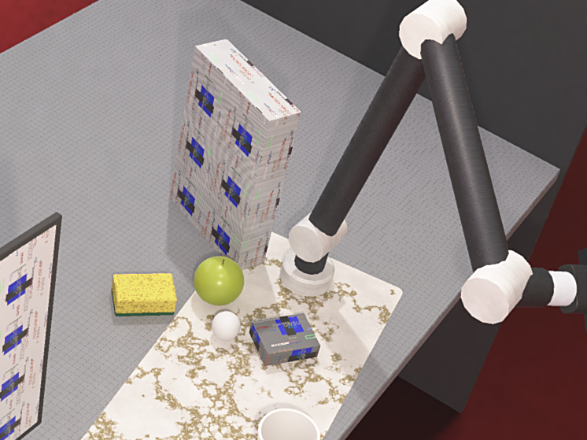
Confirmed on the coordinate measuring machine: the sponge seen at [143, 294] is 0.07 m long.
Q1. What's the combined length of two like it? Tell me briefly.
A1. It works out to 0.14 m.

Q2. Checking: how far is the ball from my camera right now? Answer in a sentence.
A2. The z-distance from the camera to the ball is 1.37 m.

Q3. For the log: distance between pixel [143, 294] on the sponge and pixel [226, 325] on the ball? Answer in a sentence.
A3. As the crow flies, pixel [143, 294] on the sponge to pixel [226, 325] on the ball is 0.1 m.

